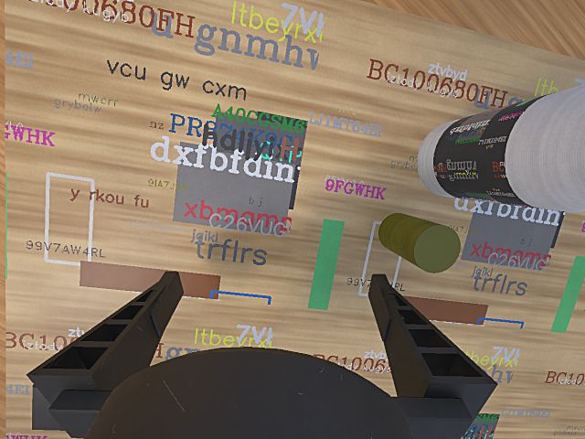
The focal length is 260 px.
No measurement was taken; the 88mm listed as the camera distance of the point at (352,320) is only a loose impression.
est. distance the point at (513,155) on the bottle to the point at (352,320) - 122mm
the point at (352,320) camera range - 169mm
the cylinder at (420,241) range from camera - 122mm
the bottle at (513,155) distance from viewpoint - 96mm
